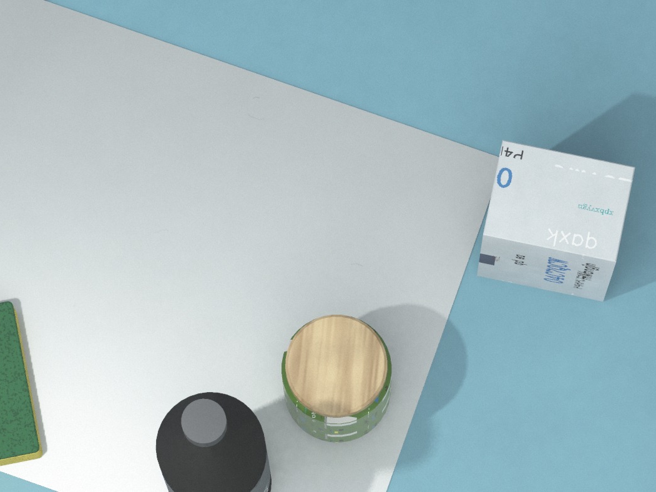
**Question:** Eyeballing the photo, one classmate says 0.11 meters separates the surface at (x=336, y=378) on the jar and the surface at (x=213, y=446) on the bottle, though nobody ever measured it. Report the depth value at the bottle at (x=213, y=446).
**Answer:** About 2.61 meters

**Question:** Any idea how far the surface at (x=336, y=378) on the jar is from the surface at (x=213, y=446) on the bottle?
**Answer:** About 0.19 meters

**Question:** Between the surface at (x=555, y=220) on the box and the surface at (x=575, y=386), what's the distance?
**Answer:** About 0.18 meters

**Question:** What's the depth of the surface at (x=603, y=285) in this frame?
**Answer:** About 2.85 meters

